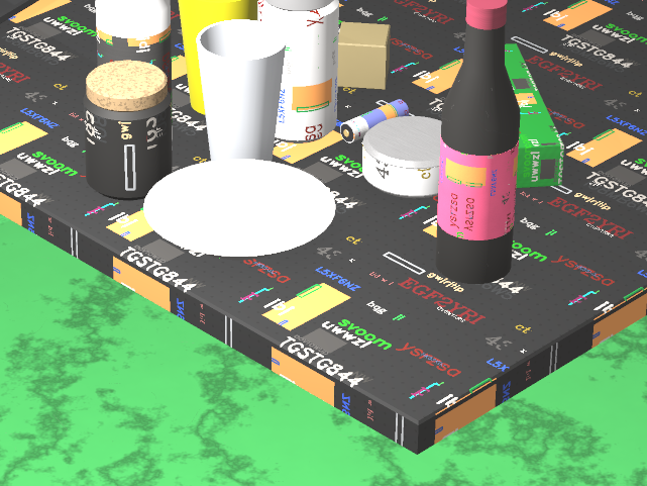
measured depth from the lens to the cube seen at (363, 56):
8 feet
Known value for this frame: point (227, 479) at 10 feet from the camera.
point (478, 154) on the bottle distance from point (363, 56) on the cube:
1 foot
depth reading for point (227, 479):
10 feet
